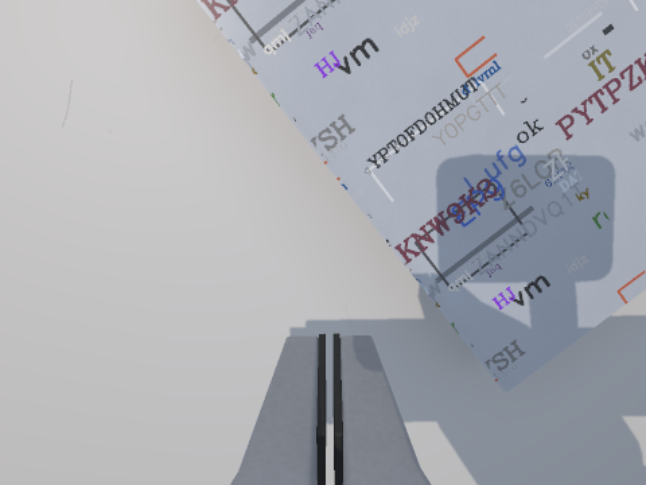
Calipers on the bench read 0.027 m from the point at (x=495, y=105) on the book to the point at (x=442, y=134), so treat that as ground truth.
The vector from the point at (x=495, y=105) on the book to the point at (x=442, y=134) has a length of 0.027 m.
